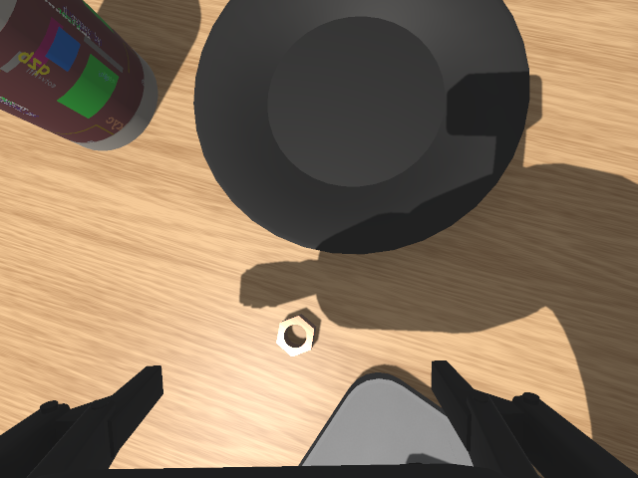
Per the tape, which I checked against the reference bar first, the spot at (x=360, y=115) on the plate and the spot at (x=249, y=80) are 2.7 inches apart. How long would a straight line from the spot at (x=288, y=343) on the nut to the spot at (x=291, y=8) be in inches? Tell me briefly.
Straight line: 7.6 inches.
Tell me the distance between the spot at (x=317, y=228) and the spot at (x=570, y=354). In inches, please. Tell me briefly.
Straight line: 5.8 inches.
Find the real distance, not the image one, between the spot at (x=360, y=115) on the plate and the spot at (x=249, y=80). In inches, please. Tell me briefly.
Straight line: 2.7 inches.
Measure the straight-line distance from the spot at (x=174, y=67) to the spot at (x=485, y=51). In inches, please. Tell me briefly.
Straight line: 7.3 inches.
